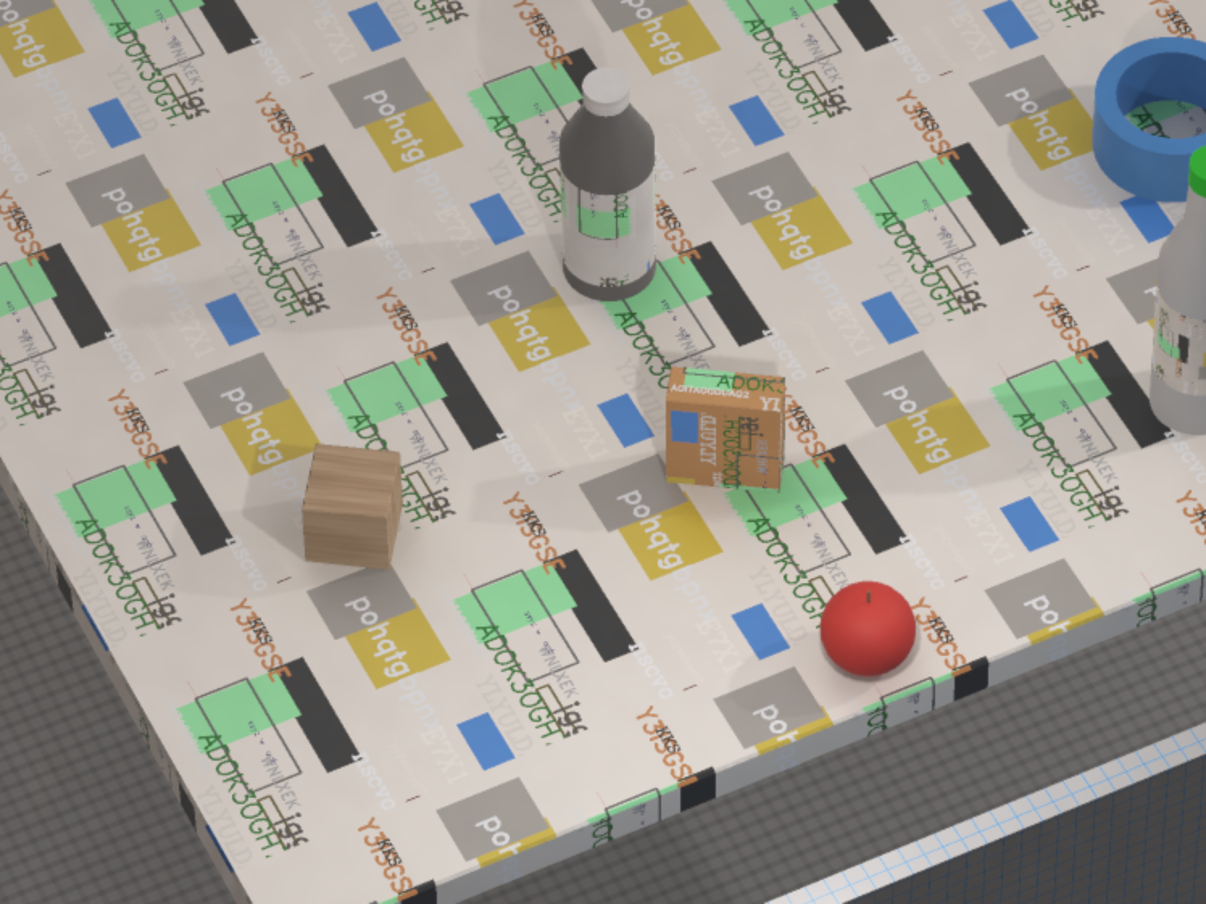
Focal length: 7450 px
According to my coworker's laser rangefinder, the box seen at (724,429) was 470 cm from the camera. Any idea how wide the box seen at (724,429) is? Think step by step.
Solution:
Depth = 470.0 cm (your figure)
Opposite edges: (667, 424), (784, 435)
Size in the image = √((784 − 667)² + (435 − 424)²) = 118 px
Real size = depth × size in the image / focal length = 470.0 × 118 / 7450 = 7.4 cm
